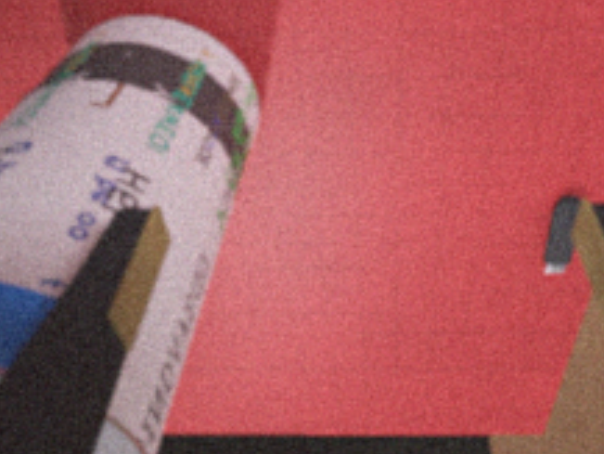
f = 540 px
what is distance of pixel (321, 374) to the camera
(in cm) About 33.1 cm from the camera.
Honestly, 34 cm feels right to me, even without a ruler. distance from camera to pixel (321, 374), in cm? Its depth is about 33.1 cm.
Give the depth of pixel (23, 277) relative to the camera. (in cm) 10.6 cm from the camera.
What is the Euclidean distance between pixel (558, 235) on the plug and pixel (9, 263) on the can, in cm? Around 19.5 cm, point to point.
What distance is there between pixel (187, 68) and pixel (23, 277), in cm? ~7.6 cm
